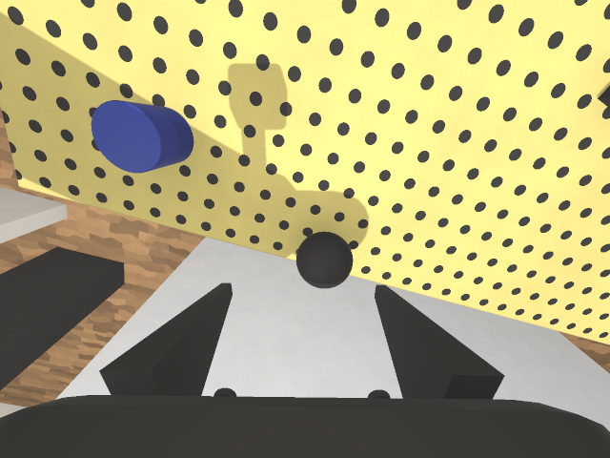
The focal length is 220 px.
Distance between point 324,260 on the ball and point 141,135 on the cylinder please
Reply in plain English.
Just about 126 mm.
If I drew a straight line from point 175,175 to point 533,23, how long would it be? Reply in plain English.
Around 243 mm.
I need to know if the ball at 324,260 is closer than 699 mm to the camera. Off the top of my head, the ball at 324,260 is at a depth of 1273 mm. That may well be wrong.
yes
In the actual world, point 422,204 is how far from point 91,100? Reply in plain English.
It's about 242 mm.
